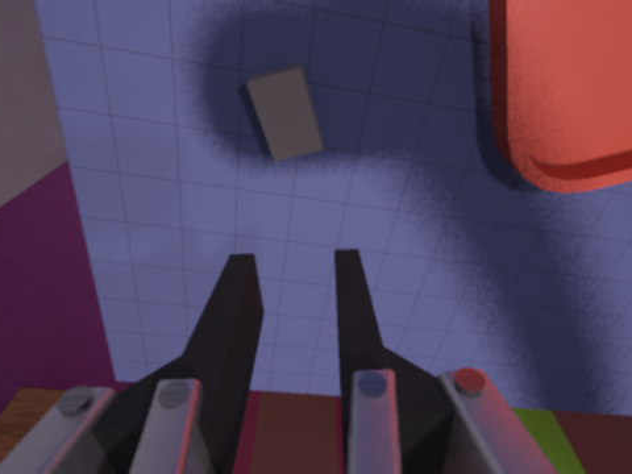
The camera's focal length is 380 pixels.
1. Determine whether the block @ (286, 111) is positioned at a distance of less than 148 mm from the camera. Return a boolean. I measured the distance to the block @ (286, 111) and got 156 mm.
False
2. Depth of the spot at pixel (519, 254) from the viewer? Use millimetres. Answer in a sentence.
The camera is 210 mm from the spot at pixel (519, 254).
